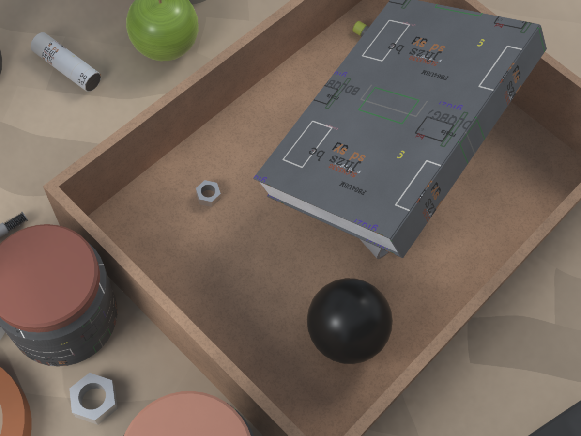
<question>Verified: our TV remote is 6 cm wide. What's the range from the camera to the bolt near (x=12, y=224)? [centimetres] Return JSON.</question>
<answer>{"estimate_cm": 67}</answer>
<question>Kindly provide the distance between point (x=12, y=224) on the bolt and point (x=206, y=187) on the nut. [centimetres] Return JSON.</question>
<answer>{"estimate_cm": 17}</answer>
